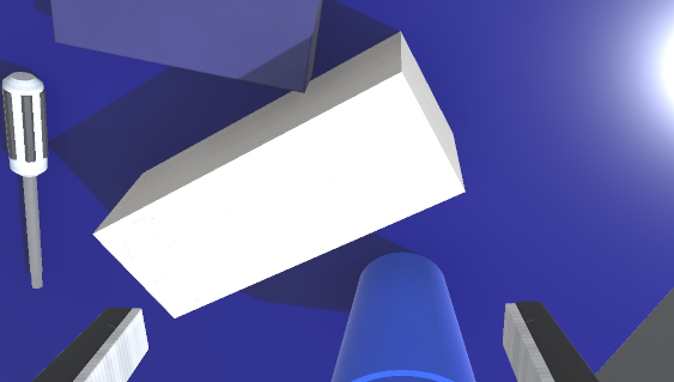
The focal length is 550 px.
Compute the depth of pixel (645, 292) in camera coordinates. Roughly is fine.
Around 27 centimetres.

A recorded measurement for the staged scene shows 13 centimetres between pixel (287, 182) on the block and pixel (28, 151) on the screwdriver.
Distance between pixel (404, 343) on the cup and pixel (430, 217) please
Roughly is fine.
8 centimetres

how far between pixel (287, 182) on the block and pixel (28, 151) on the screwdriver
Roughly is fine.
Straight line: 13 centimetres.

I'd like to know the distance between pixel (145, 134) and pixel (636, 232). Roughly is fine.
Straight line: 24 centimetres.

